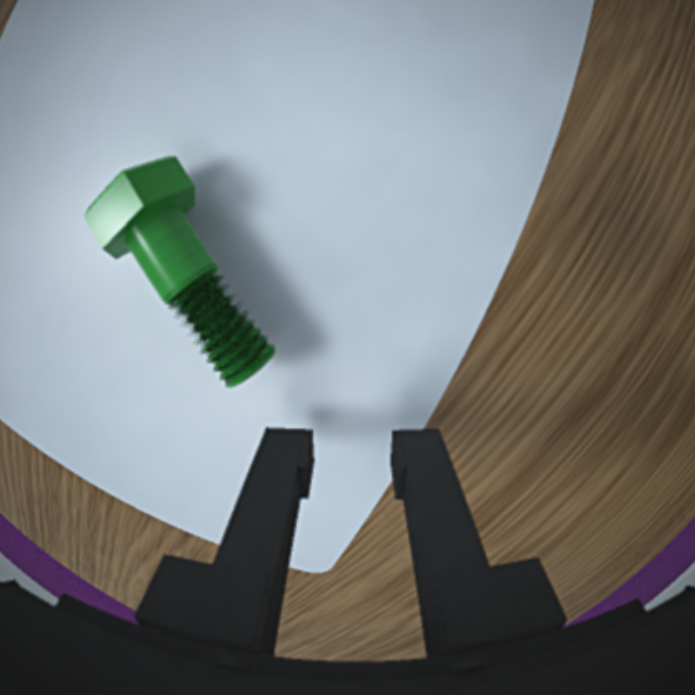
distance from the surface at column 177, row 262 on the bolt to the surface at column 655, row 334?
0.184 meters
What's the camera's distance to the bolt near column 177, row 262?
0.084 meters
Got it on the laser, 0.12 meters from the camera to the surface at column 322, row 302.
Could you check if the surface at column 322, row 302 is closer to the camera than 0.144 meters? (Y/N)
Y
